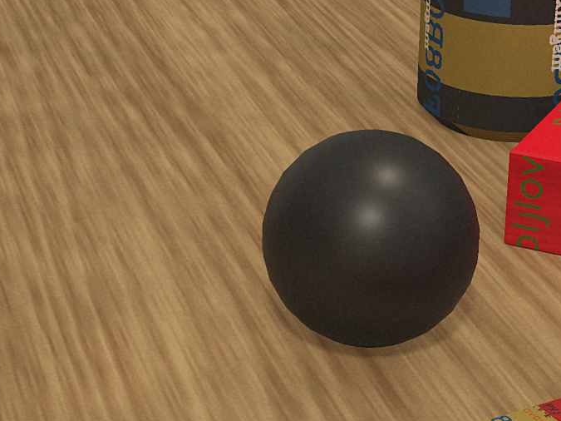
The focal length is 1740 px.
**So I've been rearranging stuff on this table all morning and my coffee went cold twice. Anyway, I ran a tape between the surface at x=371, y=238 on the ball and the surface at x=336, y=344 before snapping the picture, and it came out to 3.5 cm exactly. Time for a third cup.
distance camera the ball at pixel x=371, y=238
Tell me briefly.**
The depth is 32.7 cm.

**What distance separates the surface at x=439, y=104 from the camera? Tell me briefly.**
Depth: 45.5 cm.

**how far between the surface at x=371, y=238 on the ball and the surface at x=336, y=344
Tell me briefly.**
Based on your figure, 3.5 cm.

